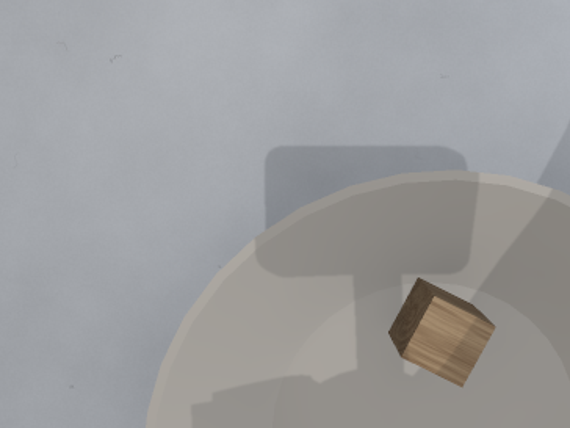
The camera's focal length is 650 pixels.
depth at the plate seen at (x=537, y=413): 23.2 centimeters
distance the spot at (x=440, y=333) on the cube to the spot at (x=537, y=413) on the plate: 5.9 centimeters
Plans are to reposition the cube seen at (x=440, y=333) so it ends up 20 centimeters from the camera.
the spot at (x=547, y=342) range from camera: 22.8 centimeters
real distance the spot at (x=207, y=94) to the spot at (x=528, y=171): 11.1 centimeters
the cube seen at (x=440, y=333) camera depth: 20.2 centimeters
